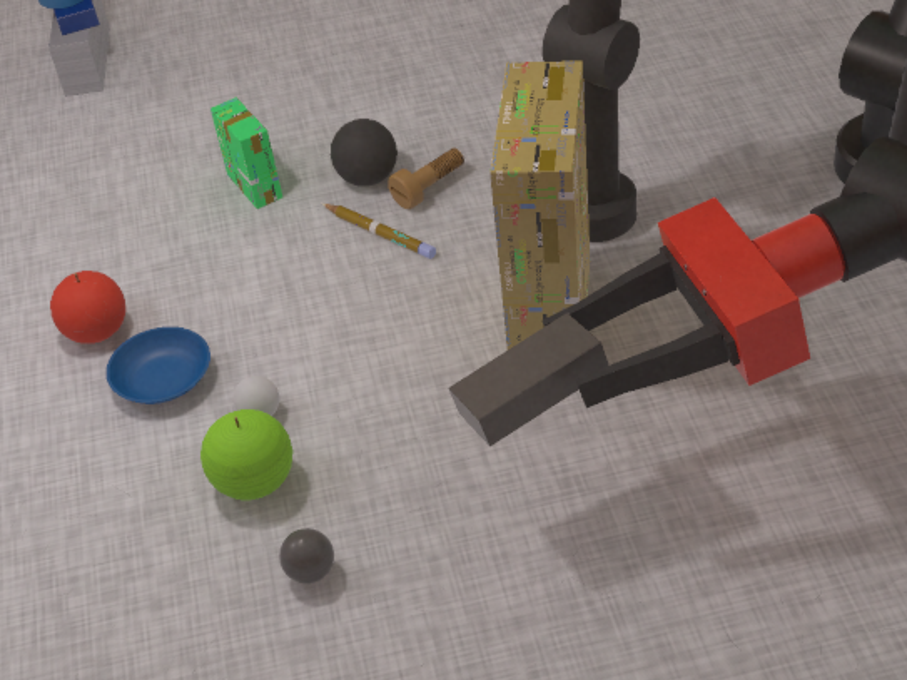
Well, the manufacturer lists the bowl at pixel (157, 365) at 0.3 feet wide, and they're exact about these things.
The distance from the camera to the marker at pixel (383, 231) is 4.6 feet.
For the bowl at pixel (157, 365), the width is 0.3 feet.
